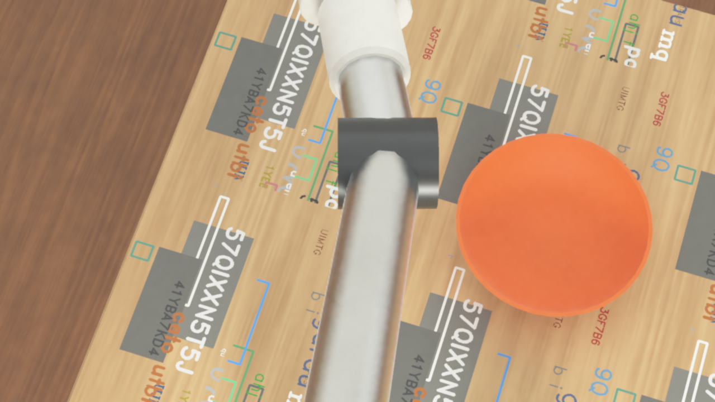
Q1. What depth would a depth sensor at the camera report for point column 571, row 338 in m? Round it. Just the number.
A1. 1.3

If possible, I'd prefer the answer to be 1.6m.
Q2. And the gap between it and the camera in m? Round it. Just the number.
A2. 1.3

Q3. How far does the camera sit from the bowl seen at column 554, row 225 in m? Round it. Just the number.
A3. 1.3

